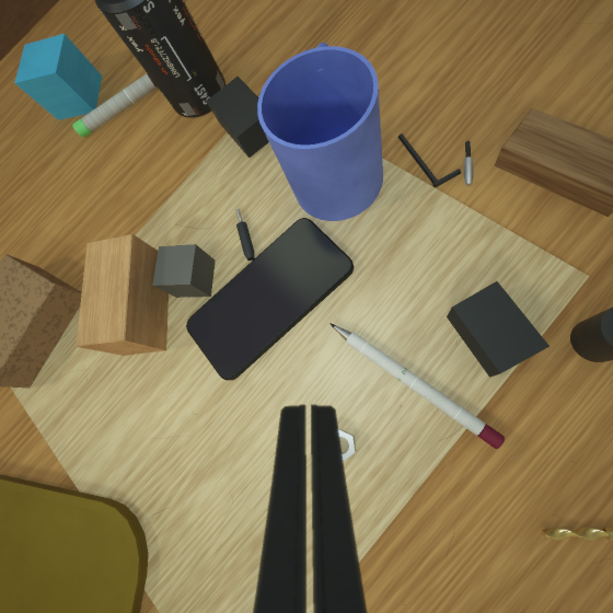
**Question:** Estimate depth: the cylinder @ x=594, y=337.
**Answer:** Estimated at 23.1 centimetres.

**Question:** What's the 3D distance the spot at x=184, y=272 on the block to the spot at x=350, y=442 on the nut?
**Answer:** Close to 19.2 centimetres.

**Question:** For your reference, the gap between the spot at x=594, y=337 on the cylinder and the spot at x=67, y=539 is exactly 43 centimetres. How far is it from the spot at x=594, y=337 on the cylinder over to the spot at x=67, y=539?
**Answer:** 43 centimetres

